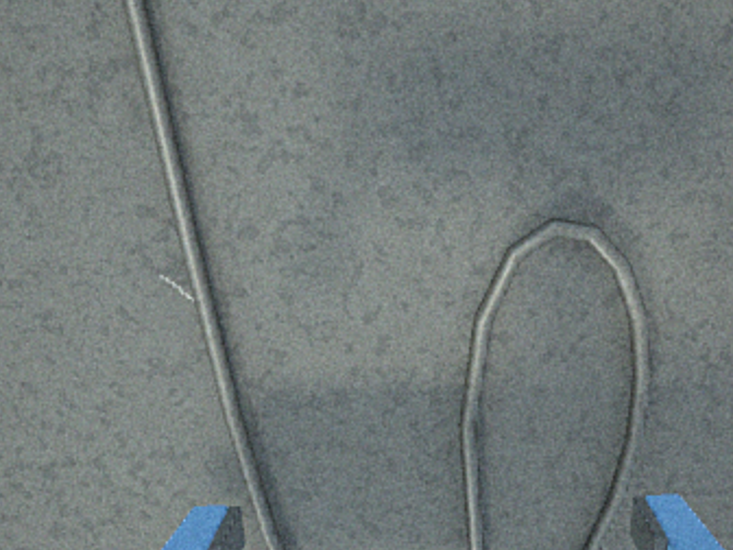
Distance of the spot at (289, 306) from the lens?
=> 15.3 centimetres.
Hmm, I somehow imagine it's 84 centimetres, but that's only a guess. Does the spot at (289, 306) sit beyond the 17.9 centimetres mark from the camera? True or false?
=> False.
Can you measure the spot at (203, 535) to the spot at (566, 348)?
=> 9.1 centimetres.
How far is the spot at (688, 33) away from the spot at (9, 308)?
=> 16.3 centimetres.
